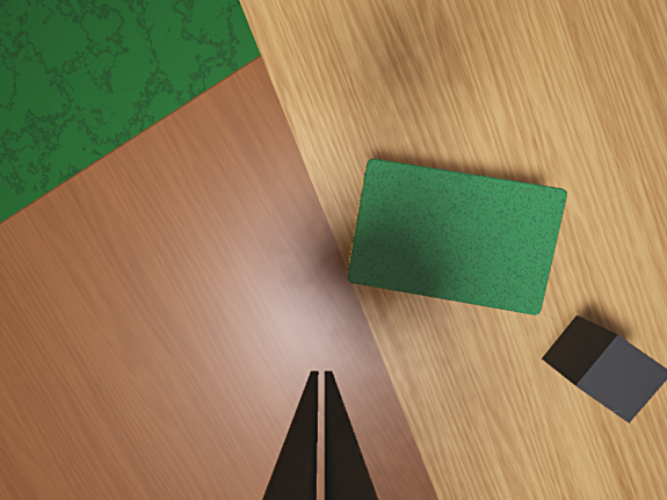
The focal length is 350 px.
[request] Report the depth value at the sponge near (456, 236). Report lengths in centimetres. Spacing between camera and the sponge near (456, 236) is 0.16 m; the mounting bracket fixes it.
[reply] 16 centimeters
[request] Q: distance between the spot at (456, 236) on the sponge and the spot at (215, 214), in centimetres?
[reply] approx. 12.5 centimeters
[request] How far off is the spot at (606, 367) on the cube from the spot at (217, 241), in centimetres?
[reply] approx. 19.7 centimeters
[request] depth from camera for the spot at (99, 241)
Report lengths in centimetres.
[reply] approx. 19.9 centimeters
